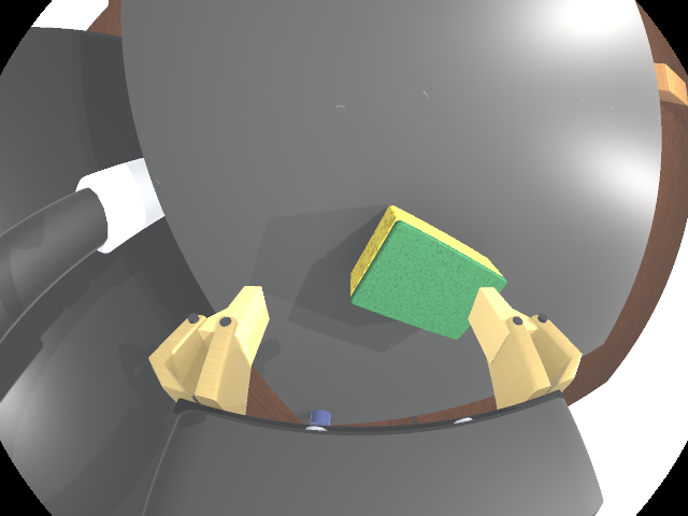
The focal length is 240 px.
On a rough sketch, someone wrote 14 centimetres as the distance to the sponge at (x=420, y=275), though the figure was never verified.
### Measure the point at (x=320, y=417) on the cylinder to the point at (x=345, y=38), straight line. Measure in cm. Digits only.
43.3

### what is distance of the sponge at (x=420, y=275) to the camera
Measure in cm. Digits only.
15.3

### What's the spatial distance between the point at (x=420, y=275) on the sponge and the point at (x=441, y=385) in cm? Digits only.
22.5

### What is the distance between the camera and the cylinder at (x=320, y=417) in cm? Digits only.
31

